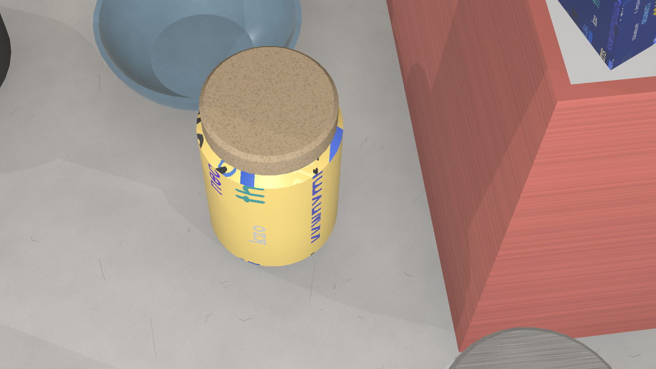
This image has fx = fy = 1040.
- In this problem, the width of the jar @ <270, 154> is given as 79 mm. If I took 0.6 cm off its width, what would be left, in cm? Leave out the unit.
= 7.3
